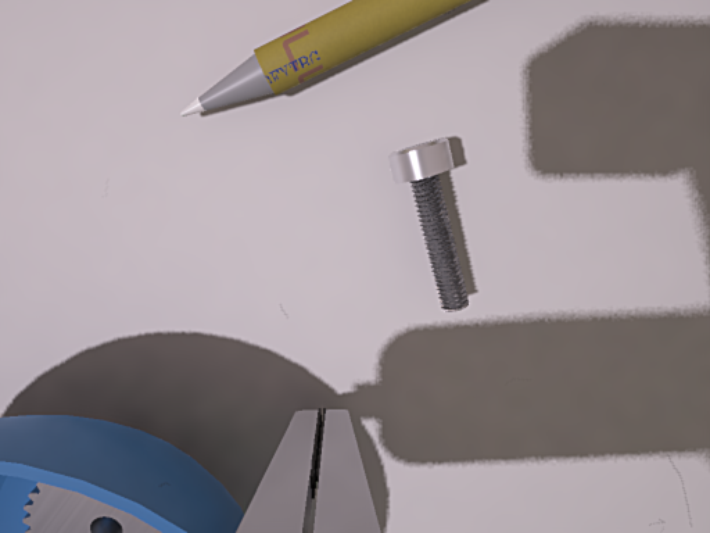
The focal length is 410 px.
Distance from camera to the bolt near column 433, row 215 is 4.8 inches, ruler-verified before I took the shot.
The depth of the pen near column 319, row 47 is 4.3 inches.
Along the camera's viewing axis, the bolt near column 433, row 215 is 4.8 inches out.
